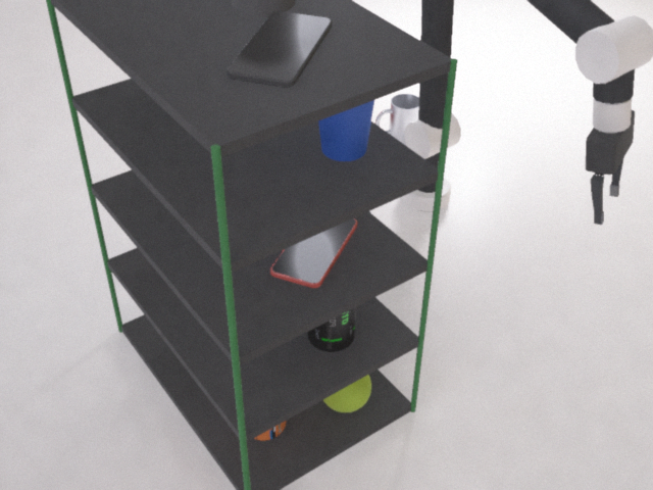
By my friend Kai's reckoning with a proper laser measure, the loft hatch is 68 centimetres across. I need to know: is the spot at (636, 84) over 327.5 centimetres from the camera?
nope

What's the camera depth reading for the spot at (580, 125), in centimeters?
193.5 centimetres

